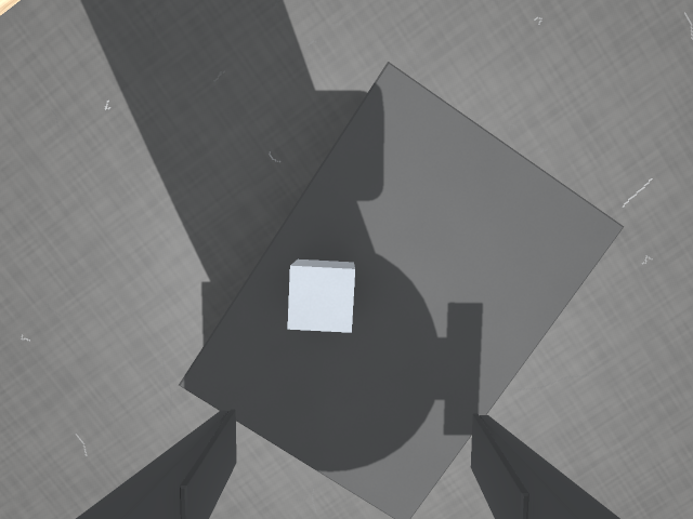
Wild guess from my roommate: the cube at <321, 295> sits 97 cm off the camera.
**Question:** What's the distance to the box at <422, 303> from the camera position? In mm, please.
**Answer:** Looks like 145 millimeters.

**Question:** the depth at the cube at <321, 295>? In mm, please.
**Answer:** Depth: 124 millimeters.

